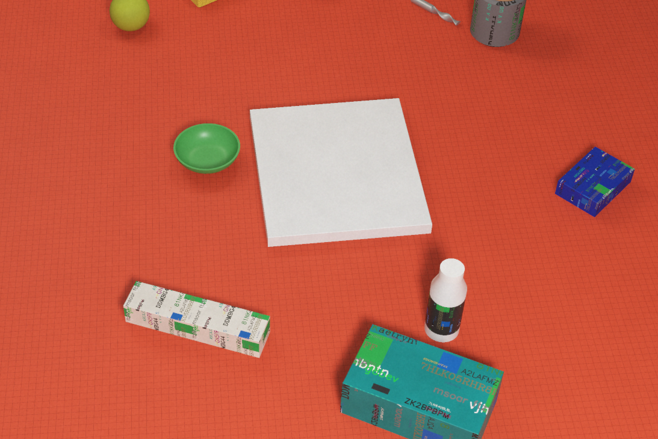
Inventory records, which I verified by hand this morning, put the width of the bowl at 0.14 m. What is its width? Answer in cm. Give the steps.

True size: about 14.0 cm (from the question)
No estimate is needed, so the answer is 14.0 cm.
